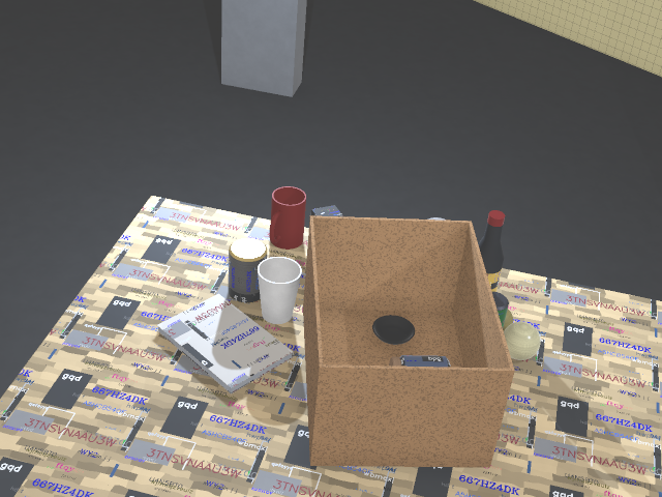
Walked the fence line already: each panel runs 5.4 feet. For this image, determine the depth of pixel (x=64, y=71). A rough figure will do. approximately 14 feet
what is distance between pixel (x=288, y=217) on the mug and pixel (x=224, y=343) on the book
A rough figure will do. approximately 1 foot
